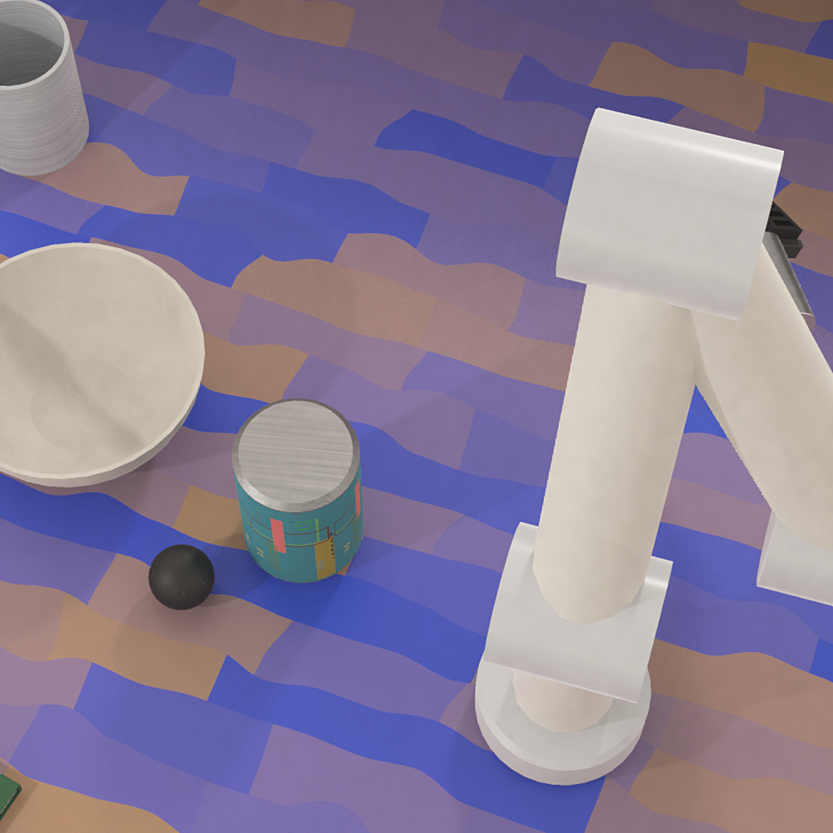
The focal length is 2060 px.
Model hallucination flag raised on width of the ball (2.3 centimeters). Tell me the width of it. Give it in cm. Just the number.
3.9
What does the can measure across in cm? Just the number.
7.2
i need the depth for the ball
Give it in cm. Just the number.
122.4
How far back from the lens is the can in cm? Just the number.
117.2
